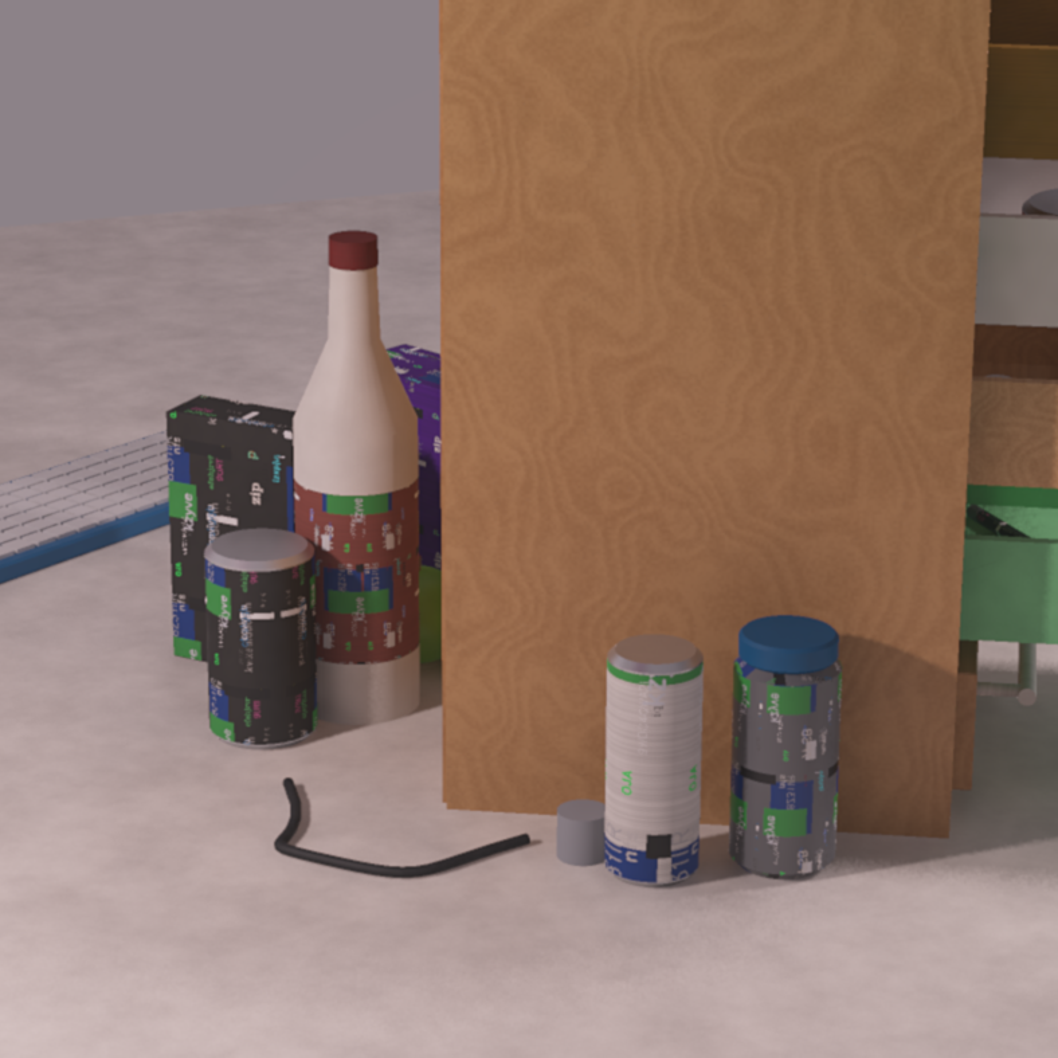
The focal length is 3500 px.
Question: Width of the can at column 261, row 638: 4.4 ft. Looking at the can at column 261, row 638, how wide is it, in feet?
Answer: That 4.4 ft doesn't fit this picture. I'd estimate 0.2 ft.

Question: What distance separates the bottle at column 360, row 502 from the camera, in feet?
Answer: about 6.9 ft

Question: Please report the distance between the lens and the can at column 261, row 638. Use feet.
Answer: about 6.9 ft

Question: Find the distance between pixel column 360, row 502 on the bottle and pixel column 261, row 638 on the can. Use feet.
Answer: about 0.3 ft

